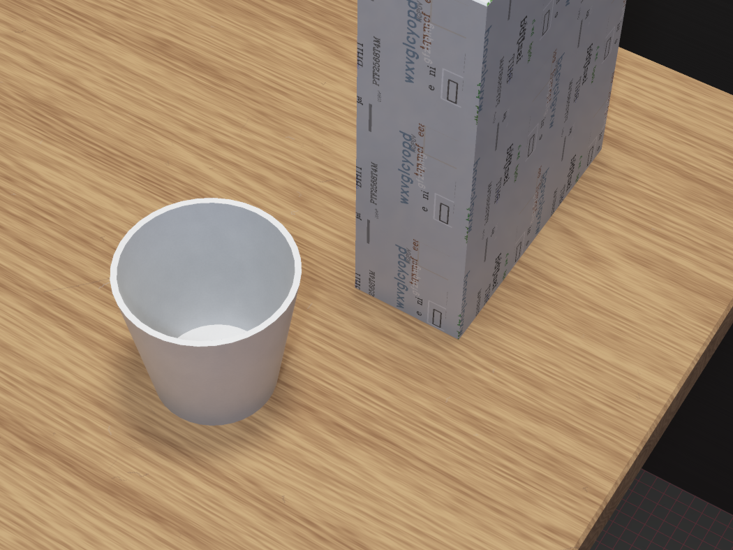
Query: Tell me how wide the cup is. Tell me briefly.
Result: Measured across, the cup comes to 8.2 centimeters.
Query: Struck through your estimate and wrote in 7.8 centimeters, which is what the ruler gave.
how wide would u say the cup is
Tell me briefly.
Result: For the cup, the width is 7.8 centimeters.
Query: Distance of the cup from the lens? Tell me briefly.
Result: The depth of the cup is 82.4 centimeters.
